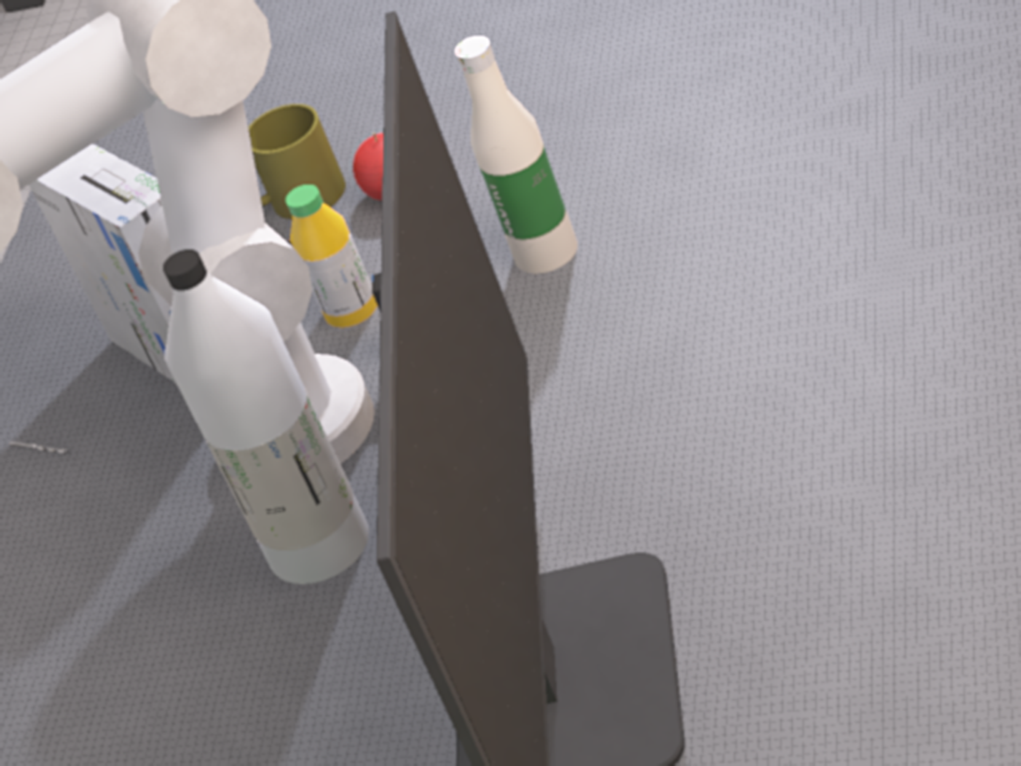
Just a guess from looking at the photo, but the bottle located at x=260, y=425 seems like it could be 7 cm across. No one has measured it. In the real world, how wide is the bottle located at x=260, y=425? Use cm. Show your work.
Depth ≈ 190.8 cm
Endpoints: (206, 438), (304, 389)
Size in pixels = √((304 − 206)² + (438 − 389)²) = 110 px
Focal length ≈ 2450 px
Physical size = depth × size in pixels / focal length = 190.8 × 110 / 2450 = 8.6 cm
